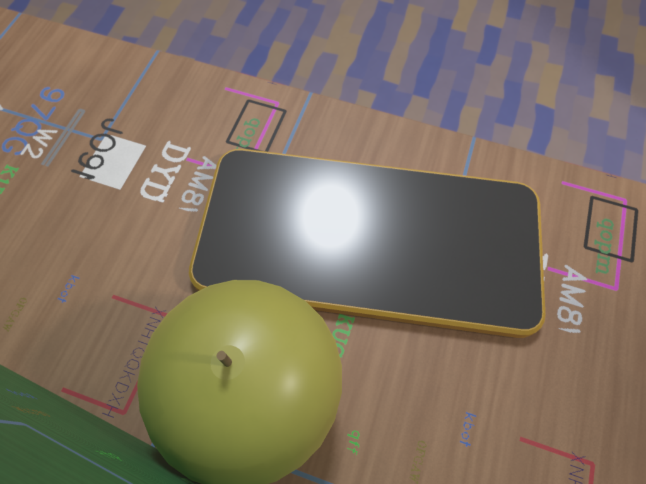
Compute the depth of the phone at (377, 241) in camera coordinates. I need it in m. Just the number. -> 0.216
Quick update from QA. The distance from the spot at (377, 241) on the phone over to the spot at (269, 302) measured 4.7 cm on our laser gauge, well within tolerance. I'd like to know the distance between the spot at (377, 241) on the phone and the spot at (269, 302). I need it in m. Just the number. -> 0.047
